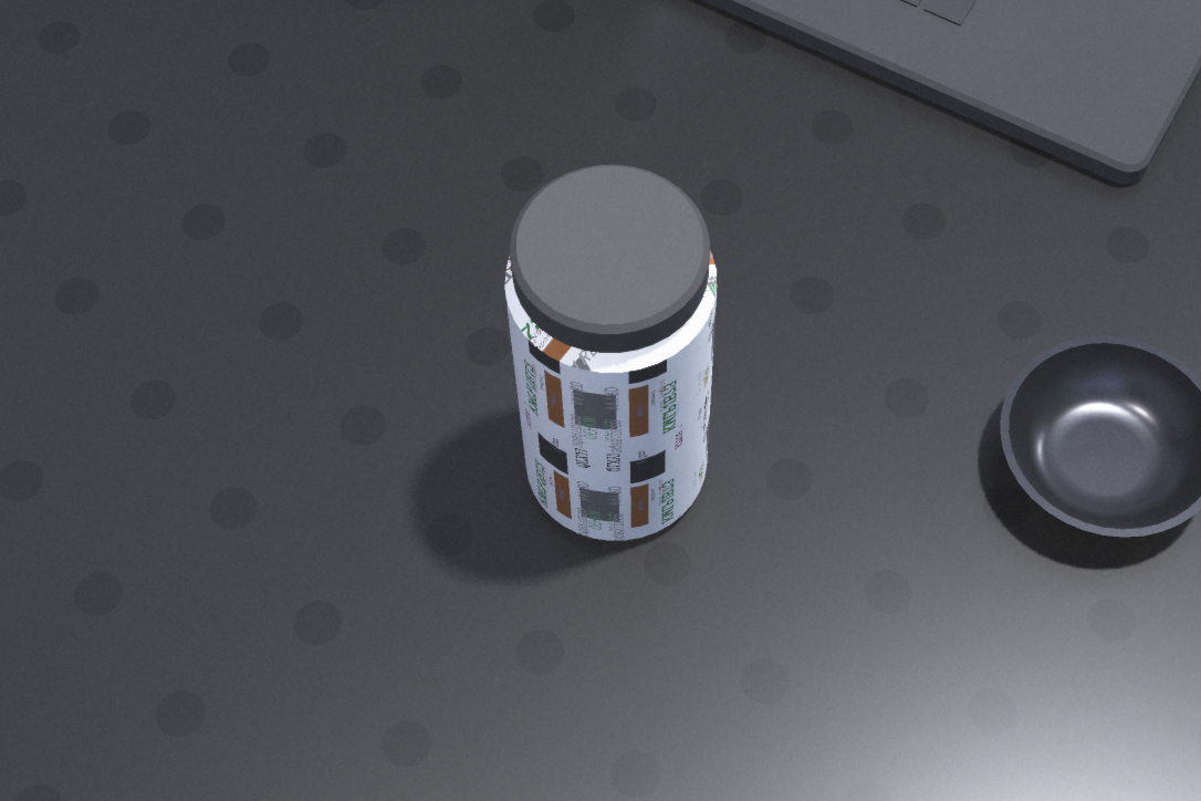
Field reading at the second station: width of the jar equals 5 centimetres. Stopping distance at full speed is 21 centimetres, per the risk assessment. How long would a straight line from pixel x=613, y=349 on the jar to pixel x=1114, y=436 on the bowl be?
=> I get 18.3 centimetres.
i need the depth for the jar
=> It's 48.9 centimetres away.
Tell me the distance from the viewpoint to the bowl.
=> The camera is 59.9 centimetres from the bowl.
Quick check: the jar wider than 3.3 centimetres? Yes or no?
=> Yes
